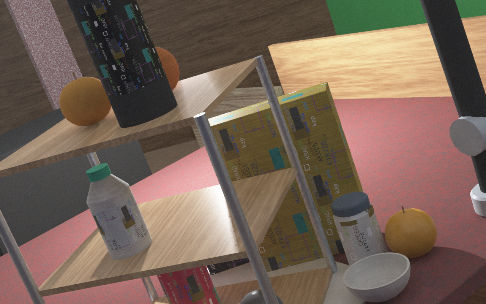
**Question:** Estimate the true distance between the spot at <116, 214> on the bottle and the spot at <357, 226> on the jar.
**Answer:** 13.7 inches

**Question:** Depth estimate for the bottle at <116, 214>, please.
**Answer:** 36.9 inches

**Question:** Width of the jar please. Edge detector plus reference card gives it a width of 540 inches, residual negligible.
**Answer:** 540 inches can't be right. It looks like about 2.3 inches.

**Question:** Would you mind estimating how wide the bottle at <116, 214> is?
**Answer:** 2.3 inches

